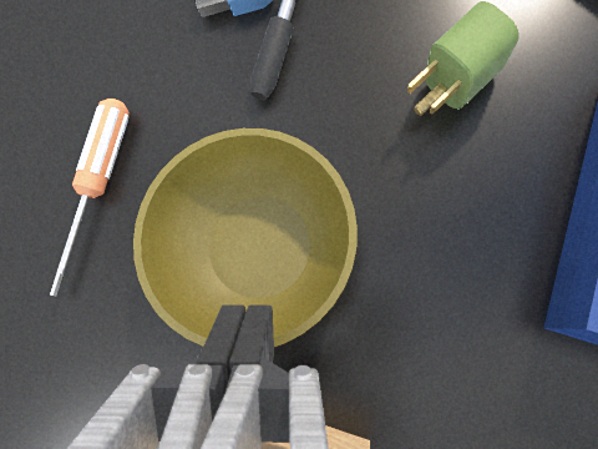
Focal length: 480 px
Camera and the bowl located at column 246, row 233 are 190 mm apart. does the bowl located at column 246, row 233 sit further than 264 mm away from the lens No.
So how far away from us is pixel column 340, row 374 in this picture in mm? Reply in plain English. The camera is separated from pixel column 340, row 374 by 178 mm.
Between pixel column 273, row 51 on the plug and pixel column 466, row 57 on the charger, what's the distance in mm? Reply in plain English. The distance from pixel column 273, row 51 on the plug to pixel column 466, row 57 on the charger is 77 mm.
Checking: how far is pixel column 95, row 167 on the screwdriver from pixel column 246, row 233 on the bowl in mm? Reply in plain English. Measured point to point, pixel column 95, row 167 on the screwdriver and pixel column 246, row 233 on the bowl are 65 mm apart.
